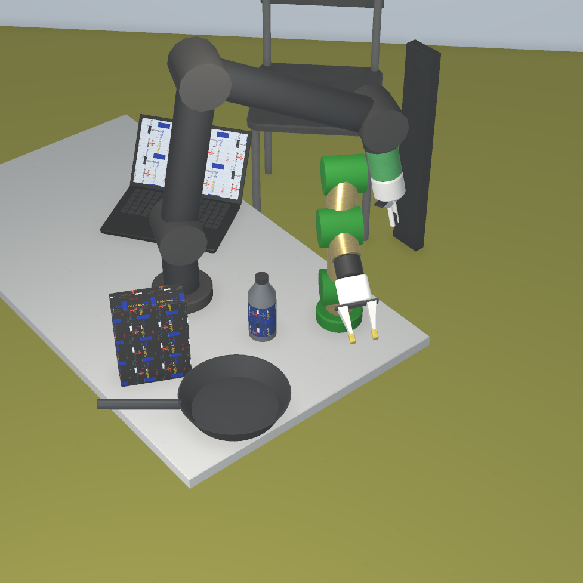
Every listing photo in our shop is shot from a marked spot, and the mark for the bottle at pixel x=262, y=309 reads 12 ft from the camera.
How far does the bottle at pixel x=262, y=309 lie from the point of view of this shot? 12 ft
